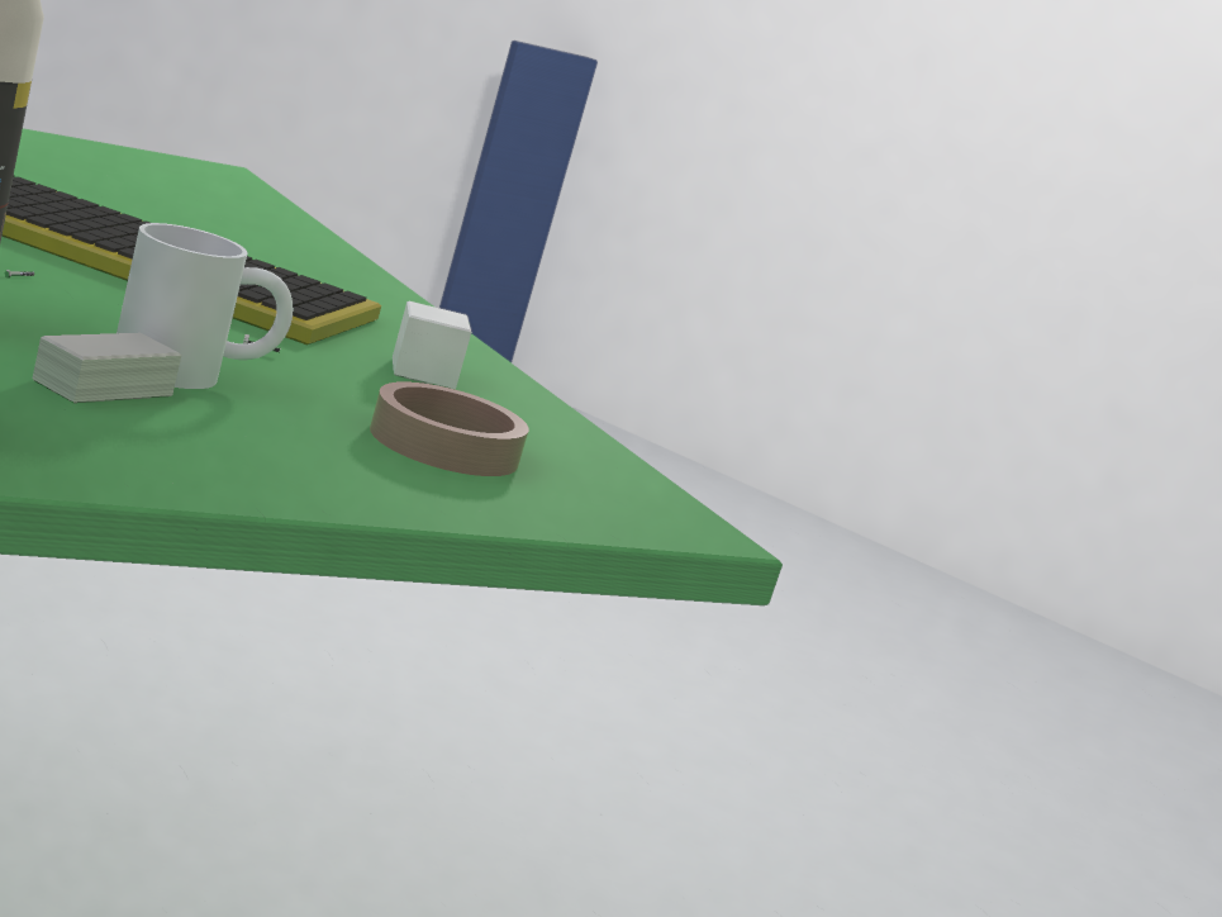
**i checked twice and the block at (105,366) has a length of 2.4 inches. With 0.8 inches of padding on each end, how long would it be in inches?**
4 inches.

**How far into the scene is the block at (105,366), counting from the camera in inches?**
30.7 inches.

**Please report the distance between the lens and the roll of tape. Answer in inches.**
32.1 inches.

